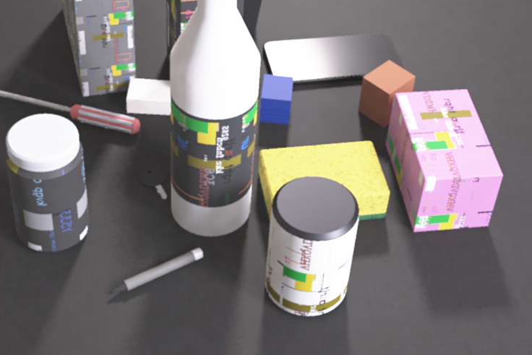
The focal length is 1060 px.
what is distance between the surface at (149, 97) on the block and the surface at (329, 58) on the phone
approx 8.5 inches
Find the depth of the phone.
Close to 47.2 inches.
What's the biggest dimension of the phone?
5.9 inches, roughly.
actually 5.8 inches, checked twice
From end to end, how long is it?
It's 5.8 inches long.
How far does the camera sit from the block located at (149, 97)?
Depth: 42.7 inches.
